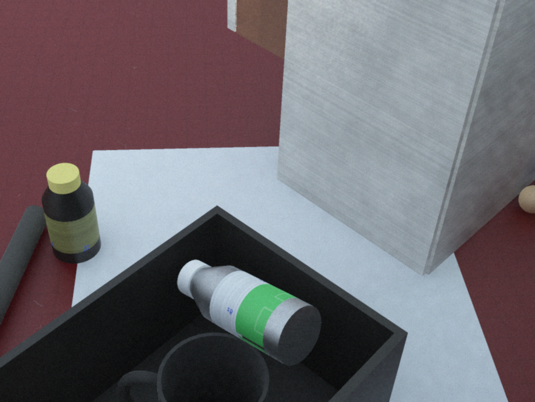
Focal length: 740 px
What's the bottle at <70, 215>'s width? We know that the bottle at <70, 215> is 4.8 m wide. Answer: I think there's been a mix-up: it looks like 4.8 cm, not 4.8 m.
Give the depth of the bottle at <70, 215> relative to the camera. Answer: Roughly 70.9 cm.
